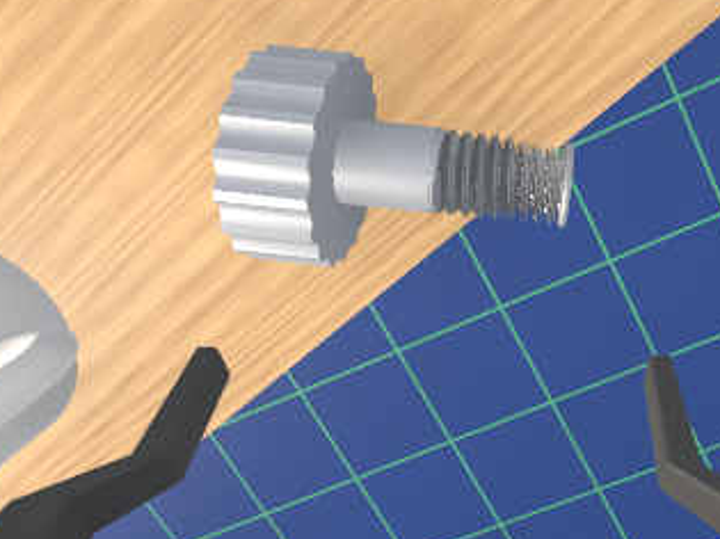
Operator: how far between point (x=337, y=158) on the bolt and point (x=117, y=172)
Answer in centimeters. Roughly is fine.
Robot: It comes to 8 cm.
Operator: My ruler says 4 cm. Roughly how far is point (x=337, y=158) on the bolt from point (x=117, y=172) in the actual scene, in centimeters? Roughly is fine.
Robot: From what you told me, 4 cm.
